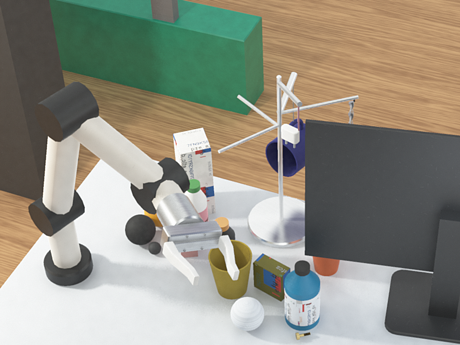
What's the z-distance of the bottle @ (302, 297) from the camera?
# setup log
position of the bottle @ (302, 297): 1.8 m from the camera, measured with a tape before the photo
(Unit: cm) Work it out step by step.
Depth = 180.0 cm (from the question)
There's nothing to calculate: the depth is 180.0 cm.
